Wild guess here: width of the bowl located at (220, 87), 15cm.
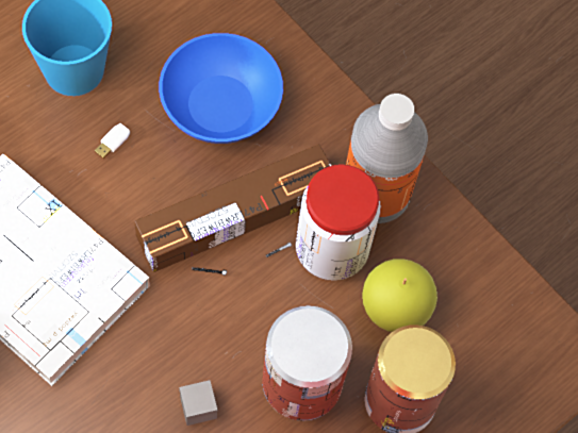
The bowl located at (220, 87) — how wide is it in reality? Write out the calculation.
Distance from the camera: about 143.1 cm
Edge pixels: (160, 88), (282, 88)
Apparent size = 282 - 160 = 122 px
Focal length: about 1440 px
Actual size = distance from the camera * apparent size / focal length = 143.1 * 122 / 1440 = 12.1 cm
